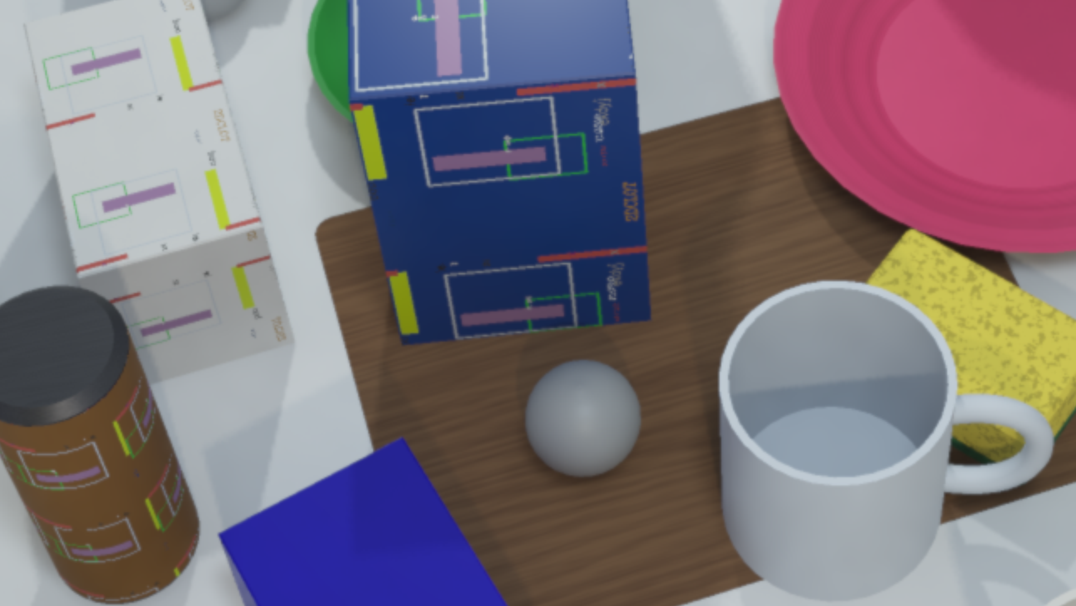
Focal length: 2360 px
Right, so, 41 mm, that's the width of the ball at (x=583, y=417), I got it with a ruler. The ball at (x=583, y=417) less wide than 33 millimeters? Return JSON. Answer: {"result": false}
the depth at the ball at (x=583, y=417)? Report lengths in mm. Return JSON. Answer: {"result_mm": 845}
